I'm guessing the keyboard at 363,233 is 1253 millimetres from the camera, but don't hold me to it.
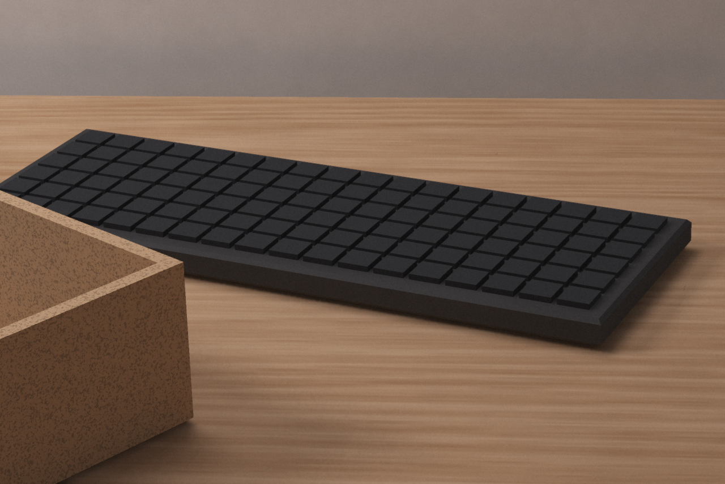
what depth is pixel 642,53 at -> 1458 millimetres
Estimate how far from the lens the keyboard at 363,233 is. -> 1194 millimetres
